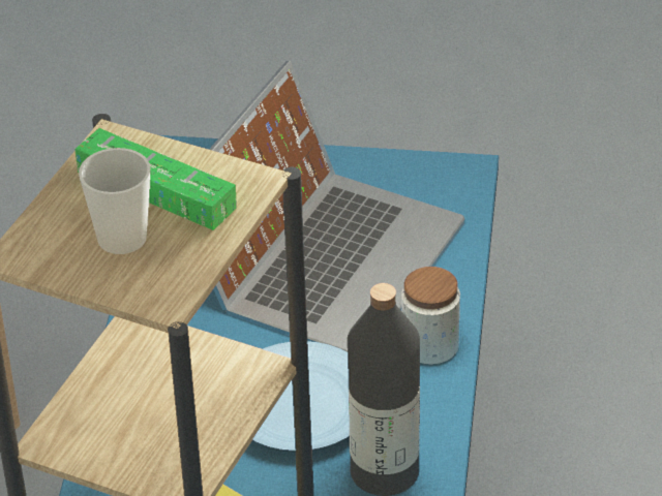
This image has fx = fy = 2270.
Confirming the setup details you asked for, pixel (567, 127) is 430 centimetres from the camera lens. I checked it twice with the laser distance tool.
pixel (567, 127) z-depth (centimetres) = 430
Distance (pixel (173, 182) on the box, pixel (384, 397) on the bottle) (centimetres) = 45
